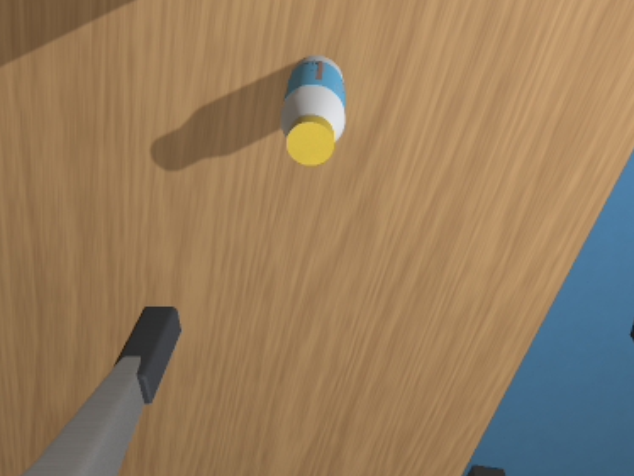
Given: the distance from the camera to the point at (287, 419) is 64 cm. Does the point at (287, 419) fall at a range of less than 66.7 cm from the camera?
Yep

